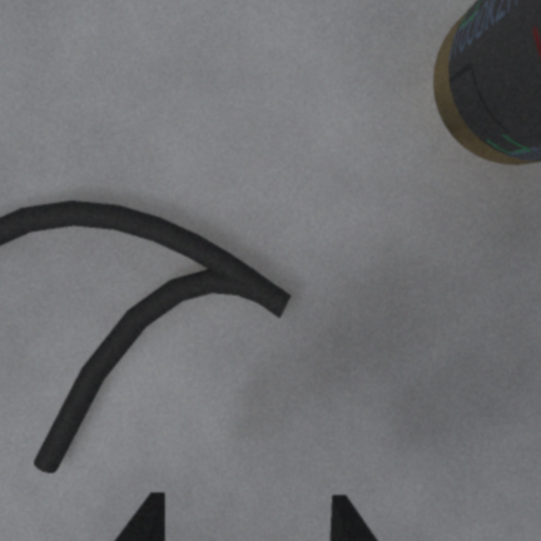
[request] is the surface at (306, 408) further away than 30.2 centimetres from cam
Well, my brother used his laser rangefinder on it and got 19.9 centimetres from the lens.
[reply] no
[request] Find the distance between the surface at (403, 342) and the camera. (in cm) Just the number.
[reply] 19.7
